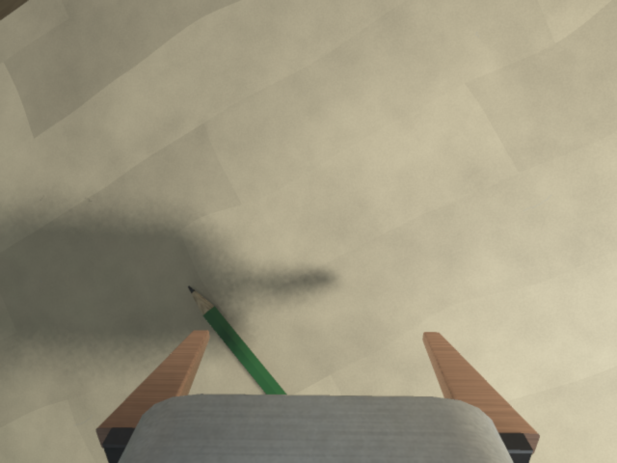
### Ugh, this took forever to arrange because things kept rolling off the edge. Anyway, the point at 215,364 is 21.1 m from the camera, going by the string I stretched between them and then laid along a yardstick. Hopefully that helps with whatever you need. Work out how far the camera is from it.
I think there's been a mix-up: it looks like 21.1 cm, not 21.1 m.

